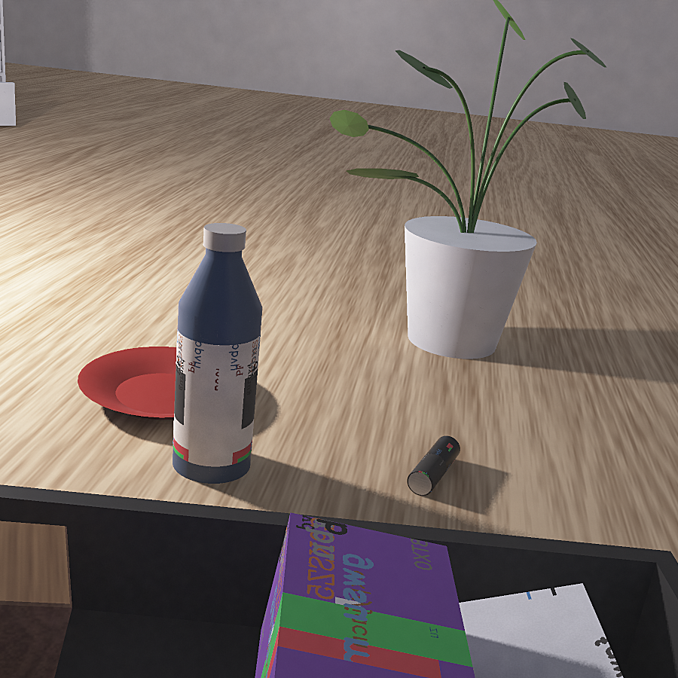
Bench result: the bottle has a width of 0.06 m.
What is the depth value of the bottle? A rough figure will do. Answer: 0.6 m.
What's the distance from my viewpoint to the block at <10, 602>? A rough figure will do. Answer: 0.36 m.
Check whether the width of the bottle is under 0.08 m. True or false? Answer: True.
